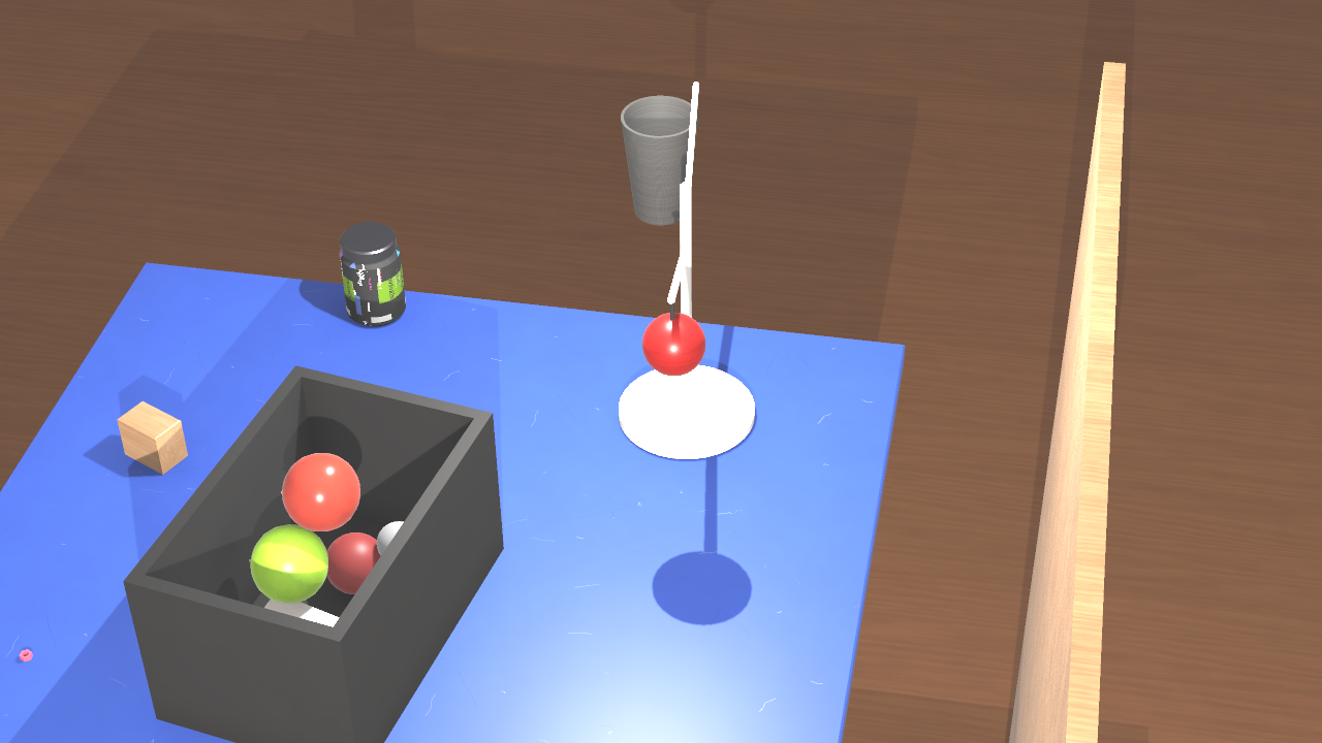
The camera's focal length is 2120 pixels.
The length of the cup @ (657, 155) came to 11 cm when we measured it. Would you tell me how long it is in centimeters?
11 cm.
